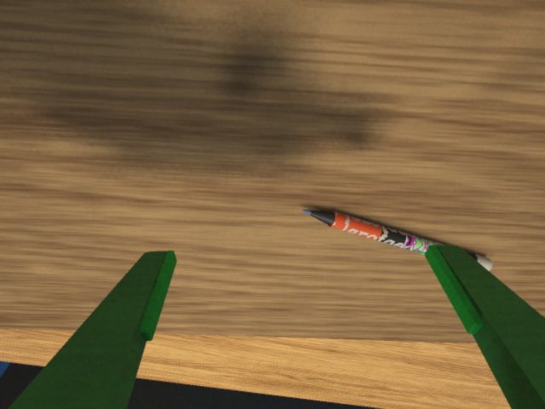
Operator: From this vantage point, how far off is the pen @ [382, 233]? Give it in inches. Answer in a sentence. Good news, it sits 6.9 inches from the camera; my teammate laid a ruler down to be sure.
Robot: In camera coordinates, the pen @ [382, 233] has a depth of 6.9 inches.
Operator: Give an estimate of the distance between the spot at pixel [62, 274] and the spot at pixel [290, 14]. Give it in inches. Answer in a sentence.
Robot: Taking depth into account, the spot at pixel [62, 274] and the spot at pixel [290, 14] are 8.8 inches apart.
